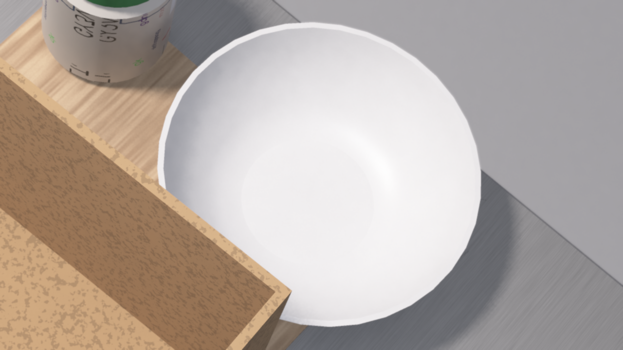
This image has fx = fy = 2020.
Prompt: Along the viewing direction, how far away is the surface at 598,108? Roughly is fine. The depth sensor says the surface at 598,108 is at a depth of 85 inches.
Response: Depth: 85 inches.

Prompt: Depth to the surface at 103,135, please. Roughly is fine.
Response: 42 inches from the camera.

